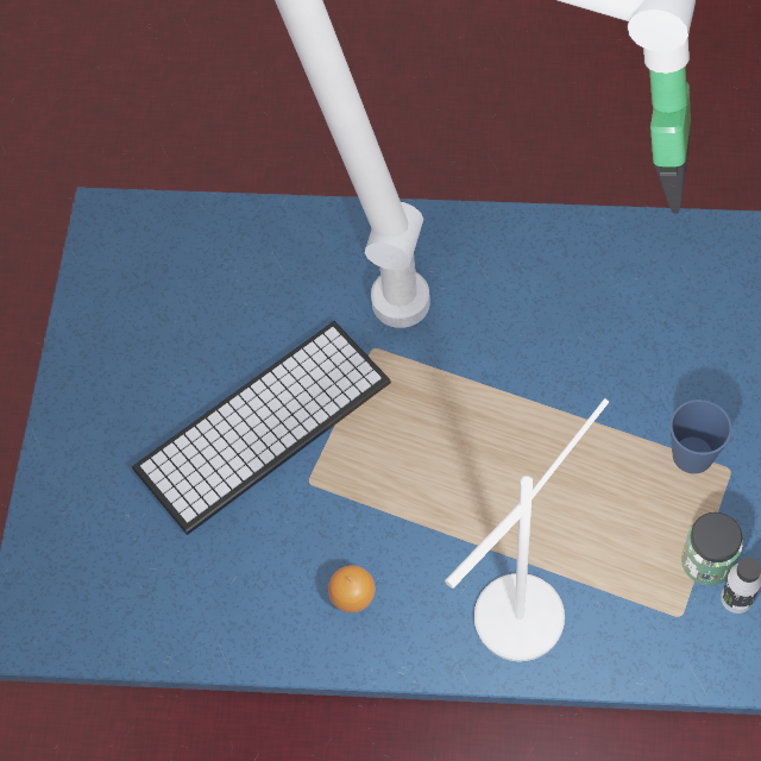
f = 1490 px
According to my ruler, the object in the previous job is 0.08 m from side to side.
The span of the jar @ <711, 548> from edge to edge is 0.07 m.
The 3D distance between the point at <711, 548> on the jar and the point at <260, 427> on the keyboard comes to 0.65 m.
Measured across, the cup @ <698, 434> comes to 0.08 m.
